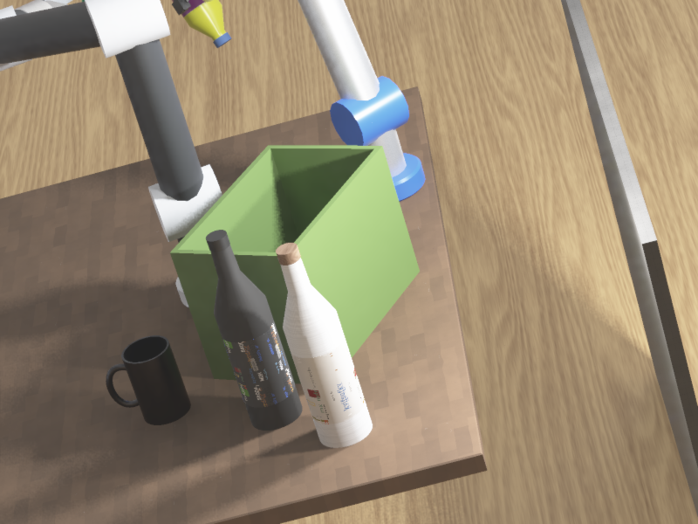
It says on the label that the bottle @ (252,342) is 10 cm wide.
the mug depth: 523 cm.
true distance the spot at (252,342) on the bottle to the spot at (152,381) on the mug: 27 cm.
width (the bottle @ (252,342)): 10 cm.
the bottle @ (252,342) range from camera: 506 cm.
